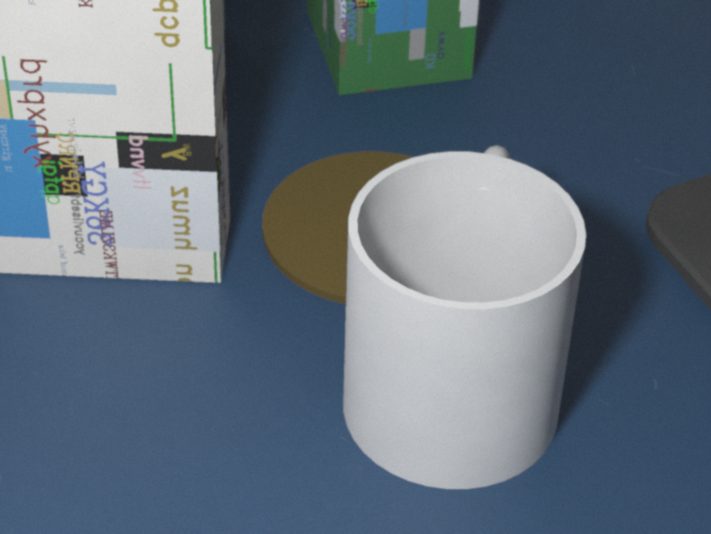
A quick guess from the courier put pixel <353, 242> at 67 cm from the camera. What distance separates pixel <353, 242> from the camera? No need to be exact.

59 cm

